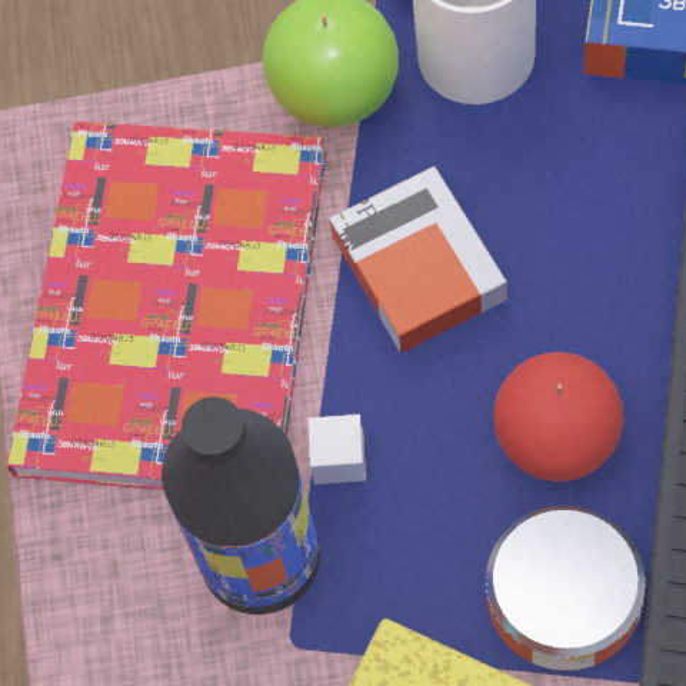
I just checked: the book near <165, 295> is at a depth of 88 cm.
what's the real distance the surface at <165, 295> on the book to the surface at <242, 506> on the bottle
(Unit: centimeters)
Around 17.2 cm
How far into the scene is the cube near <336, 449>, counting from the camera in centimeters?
Around 83.5 cm
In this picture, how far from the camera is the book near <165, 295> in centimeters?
88 cm
